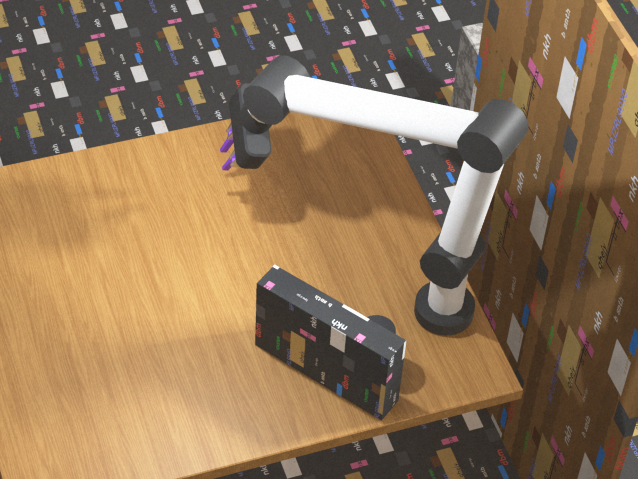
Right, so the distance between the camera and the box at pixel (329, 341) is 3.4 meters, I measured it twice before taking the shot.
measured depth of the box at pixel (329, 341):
3.4 meters.
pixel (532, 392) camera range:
4.3 meters.
